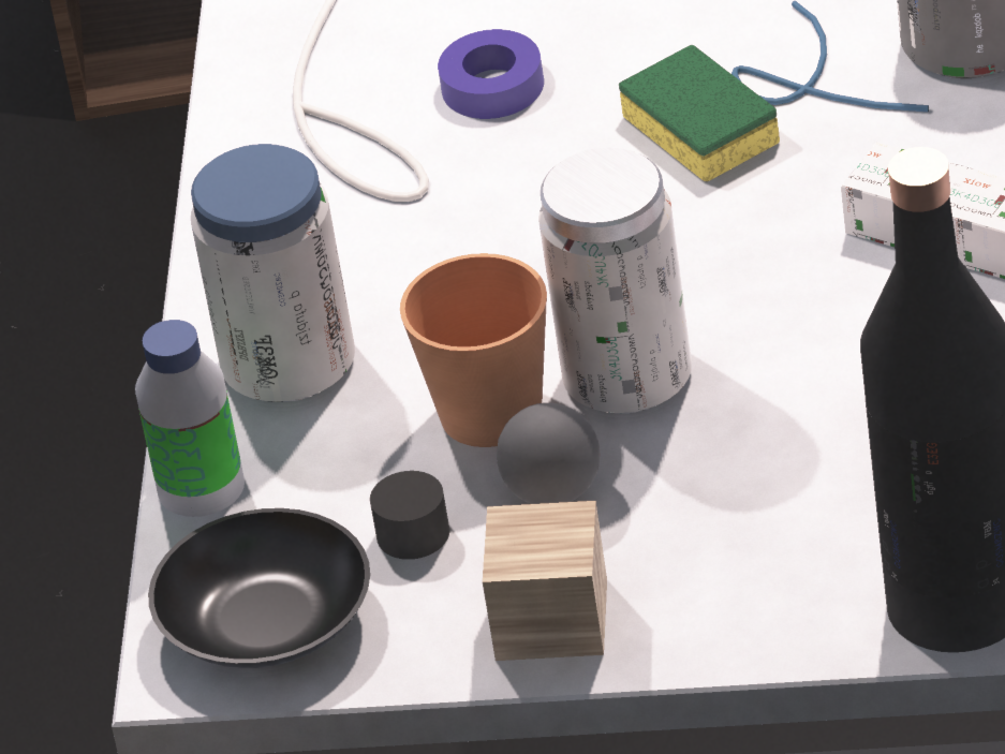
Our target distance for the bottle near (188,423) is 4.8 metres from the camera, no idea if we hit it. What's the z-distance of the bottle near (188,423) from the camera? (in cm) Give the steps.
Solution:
Physical span ≈ 4.8 cm
Edge pixels: (142, 427), (229, 408)
Span in the image = √((229 - 142)² + (427 - 408)²) = 89 px
Focal length ≈ 5740 px
Depth = focal length · physical span / span in the image = 5740 · 4.8 / 89 = 309.6 cm
